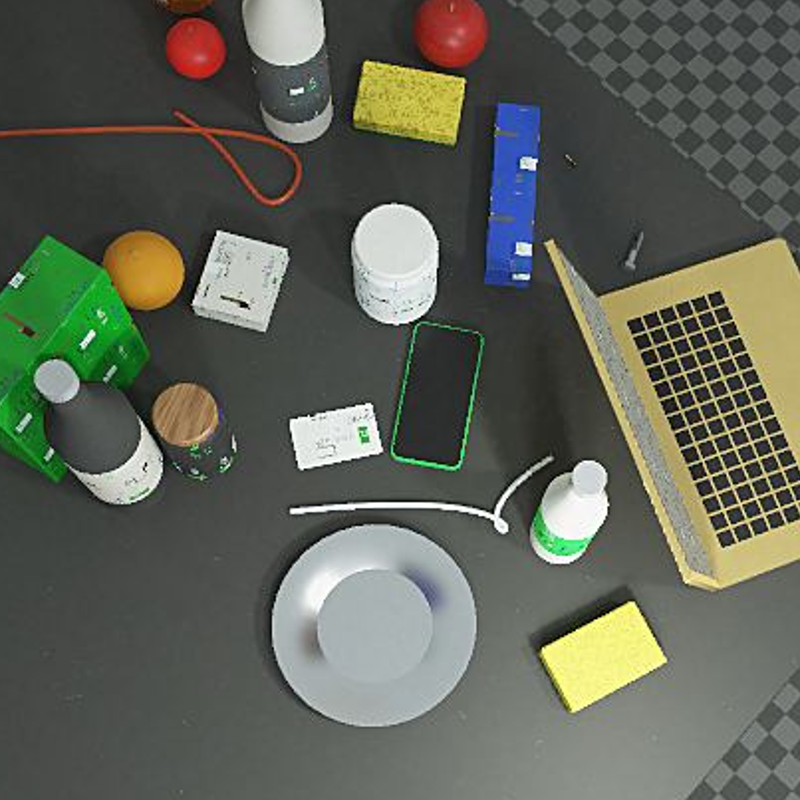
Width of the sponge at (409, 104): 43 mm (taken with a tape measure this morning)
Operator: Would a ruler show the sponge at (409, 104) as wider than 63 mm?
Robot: No.
